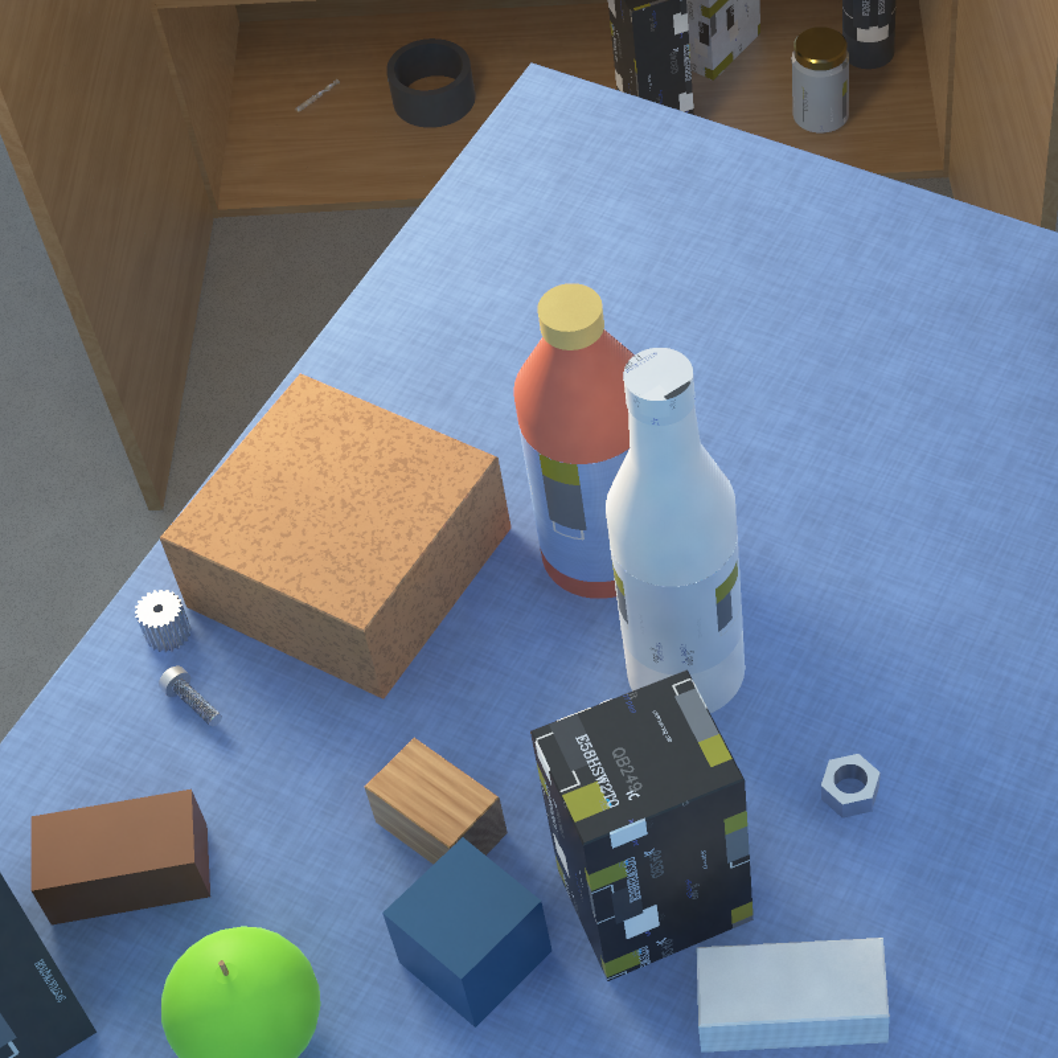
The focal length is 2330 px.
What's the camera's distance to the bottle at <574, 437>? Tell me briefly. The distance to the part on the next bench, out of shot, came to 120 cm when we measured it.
Roughly 110.4 cm.
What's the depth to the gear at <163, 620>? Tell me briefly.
117.7 cm, roughly.
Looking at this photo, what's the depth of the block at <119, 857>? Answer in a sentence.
That's 108.4 cm.
